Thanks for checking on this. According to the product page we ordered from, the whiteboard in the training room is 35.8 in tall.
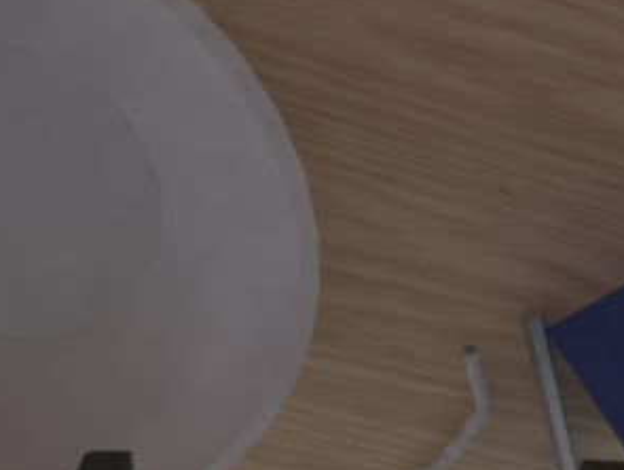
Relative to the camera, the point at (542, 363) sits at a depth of 6.5 in.
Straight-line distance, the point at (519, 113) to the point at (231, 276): 2.5 in.
